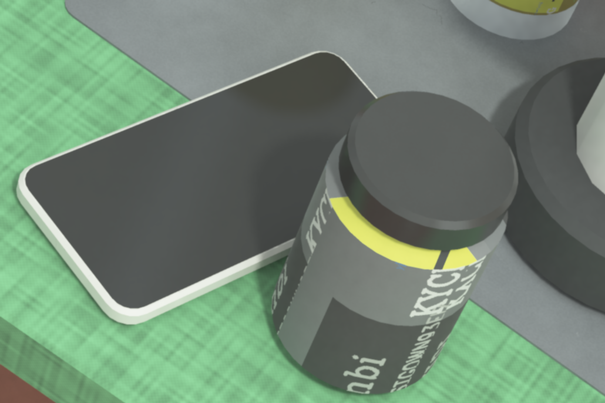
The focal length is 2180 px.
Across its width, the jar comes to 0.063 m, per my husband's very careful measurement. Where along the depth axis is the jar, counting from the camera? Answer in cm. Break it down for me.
Physical size = 6.3 cm (given)
Edge pixels: (310, 201), (476, 284)
Size in the image = sqrt((476 - 310)^2 + (284 - 201)^2) = 186 px
Depth = focal length * physical size / size in the image = 2180 * 6.3 / 186 = 73.8 cm
